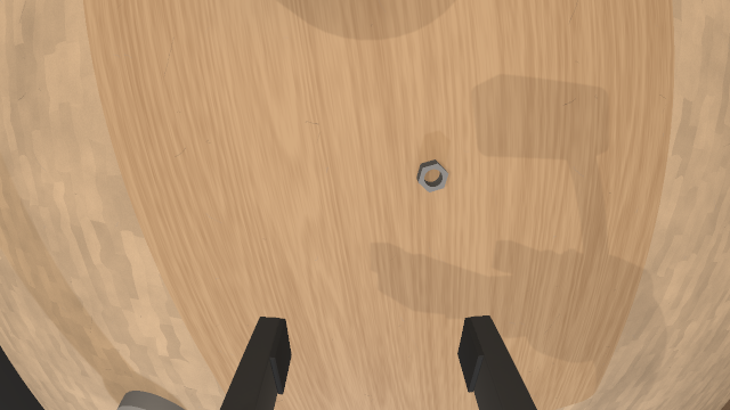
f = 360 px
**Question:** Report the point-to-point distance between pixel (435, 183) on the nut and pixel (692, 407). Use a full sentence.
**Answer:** Taking depth into account, pixel (435, 183) on the nut and pixel (692, 407) are 585 millimeters apart.

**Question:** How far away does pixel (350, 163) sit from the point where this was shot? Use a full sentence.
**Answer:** The depth of pixel (350, 163) is 169 millimeters.

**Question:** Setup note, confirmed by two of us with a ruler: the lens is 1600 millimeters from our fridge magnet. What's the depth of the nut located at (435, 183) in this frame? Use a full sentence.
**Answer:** Measured from the camera, the nut located at (435, 183) is 170 millimeters away.

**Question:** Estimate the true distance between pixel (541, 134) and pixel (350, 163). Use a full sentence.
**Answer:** Measured in 3D, the distance from pixel (541, 134) to pixel (350, 163) is 96 millimeters.

